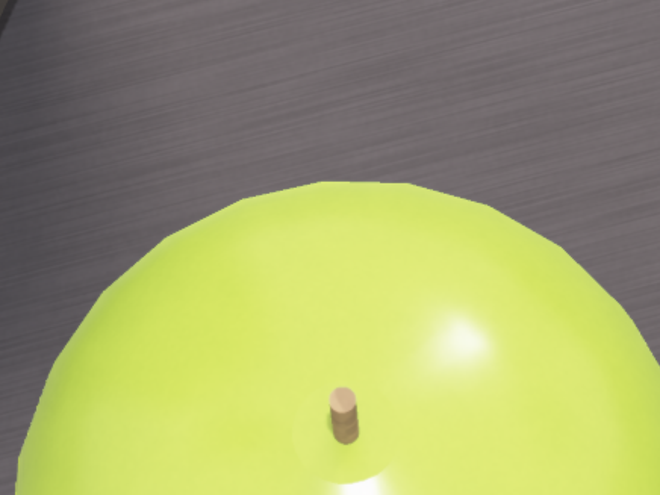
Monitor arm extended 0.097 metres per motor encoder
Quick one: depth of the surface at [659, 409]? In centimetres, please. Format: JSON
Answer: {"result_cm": 29.8}
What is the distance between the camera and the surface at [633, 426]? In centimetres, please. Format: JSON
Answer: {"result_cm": 29.2}
